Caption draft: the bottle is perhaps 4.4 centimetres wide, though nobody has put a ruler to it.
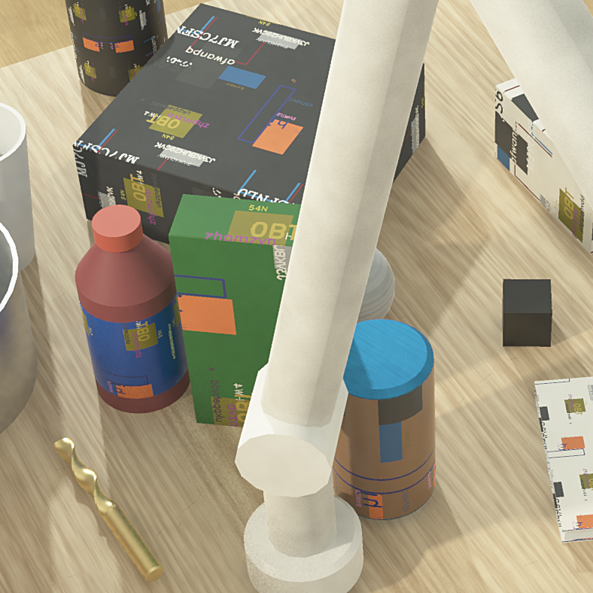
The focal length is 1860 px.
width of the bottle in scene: 6.1 centimetres
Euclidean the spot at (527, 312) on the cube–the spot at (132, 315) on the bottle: 26.7 centimetres
